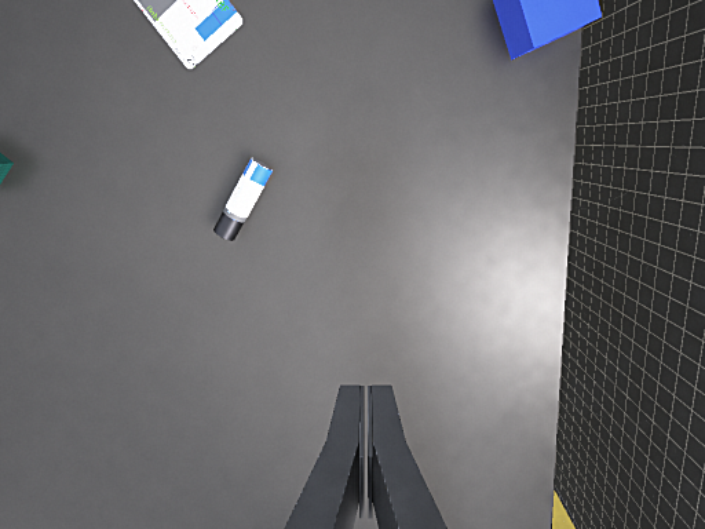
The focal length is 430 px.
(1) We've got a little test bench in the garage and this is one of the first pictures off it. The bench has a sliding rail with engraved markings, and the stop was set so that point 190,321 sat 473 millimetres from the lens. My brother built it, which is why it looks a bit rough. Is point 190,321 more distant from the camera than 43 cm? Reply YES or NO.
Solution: YES.
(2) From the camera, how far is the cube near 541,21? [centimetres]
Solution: That's 33.4 cm.
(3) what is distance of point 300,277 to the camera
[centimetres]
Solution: Depth: 45.5 cm.
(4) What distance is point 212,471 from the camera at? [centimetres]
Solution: 52.9 cm from the camera.
